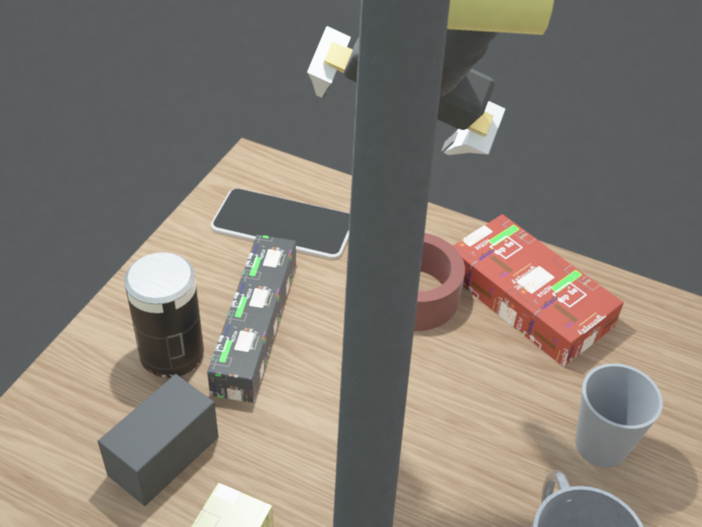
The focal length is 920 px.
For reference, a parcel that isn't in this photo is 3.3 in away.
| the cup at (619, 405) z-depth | 35.1 in |
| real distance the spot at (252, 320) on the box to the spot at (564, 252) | 15.2 in |
